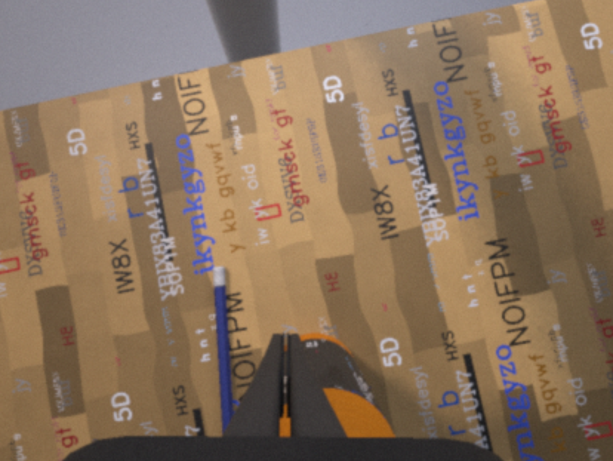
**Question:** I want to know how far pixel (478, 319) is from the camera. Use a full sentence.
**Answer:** The range from the camera to pixel (478, 319) is 267 mm.

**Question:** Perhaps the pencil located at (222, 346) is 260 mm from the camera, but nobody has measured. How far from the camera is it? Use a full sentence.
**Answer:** Seen from the camera, the pencil located at (222, 346) lies at a depth of 250 mm.

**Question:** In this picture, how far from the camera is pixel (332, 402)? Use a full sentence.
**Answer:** The depth of pixel (332, 402) is 149 mm.

